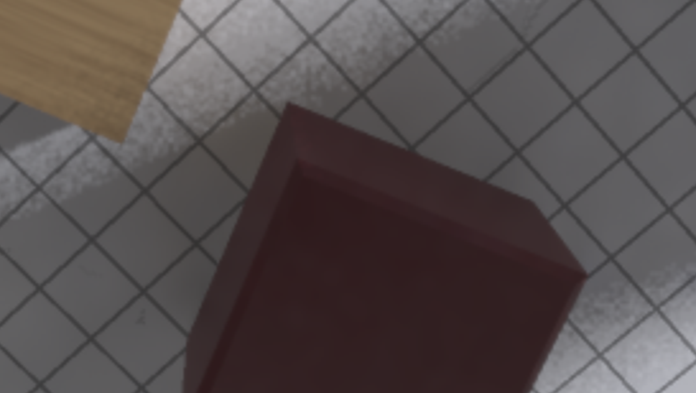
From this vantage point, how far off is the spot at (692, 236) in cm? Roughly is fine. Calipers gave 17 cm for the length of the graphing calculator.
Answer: about 21 cm
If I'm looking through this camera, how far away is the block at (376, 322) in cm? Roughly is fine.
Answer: about 17 cm
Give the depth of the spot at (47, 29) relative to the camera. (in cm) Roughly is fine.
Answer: about 17 cm
